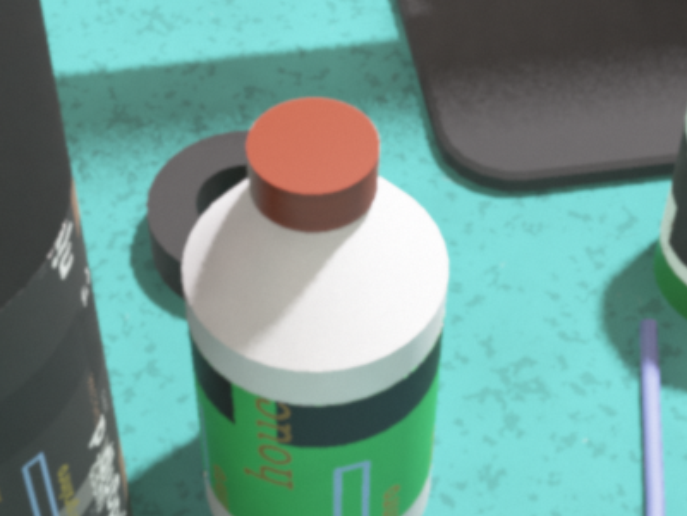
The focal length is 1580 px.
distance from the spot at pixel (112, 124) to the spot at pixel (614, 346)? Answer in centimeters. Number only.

19

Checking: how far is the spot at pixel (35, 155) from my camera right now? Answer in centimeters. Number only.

29.1

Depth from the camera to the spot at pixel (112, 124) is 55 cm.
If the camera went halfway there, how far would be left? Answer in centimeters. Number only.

27.5

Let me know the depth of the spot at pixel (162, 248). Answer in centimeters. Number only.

49

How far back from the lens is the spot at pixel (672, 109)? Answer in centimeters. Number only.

54.2

